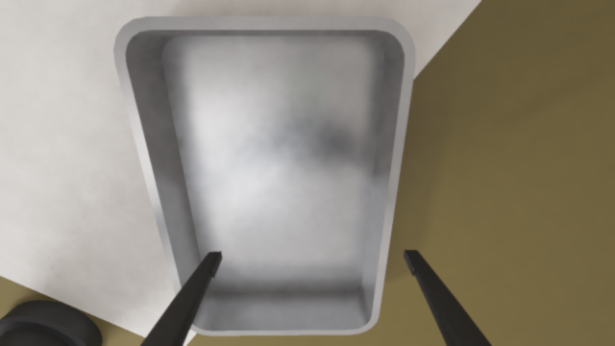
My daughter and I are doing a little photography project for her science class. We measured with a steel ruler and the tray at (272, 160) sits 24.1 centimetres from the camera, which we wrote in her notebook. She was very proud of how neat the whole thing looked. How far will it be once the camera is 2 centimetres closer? 22.1 centimetres
